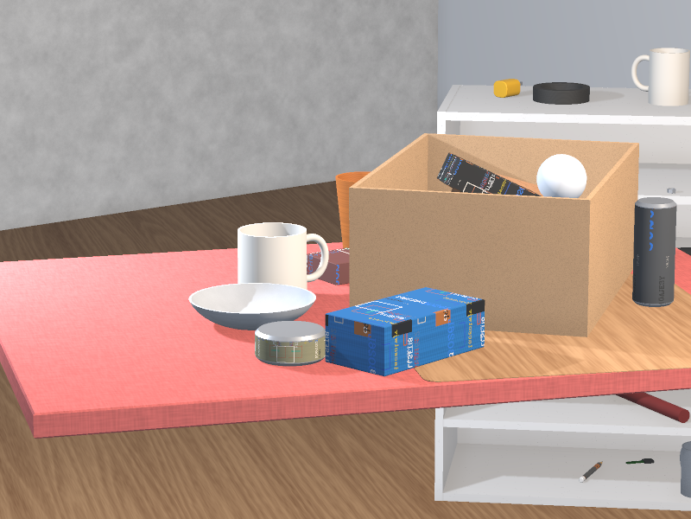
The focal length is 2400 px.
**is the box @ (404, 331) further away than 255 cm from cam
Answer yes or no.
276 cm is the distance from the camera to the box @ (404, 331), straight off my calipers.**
yes

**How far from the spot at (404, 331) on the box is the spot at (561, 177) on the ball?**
roughly 50 cm

